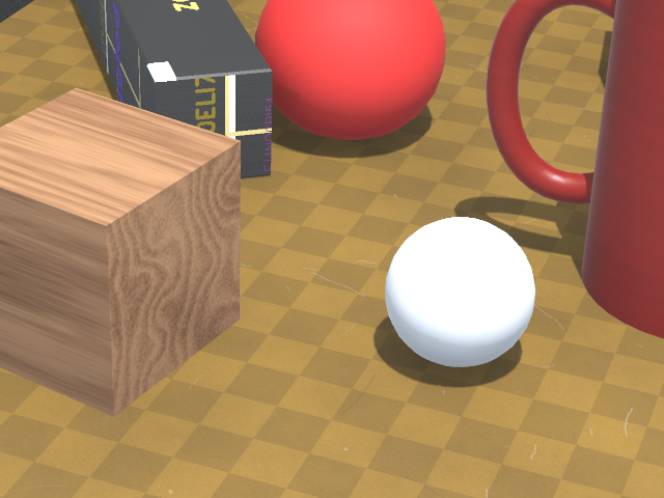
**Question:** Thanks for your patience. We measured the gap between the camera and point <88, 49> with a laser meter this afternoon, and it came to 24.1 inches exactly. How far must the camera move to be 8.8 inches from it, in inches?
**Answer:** 15.3

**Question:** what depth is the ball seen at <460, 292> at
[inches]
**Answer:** 16.3

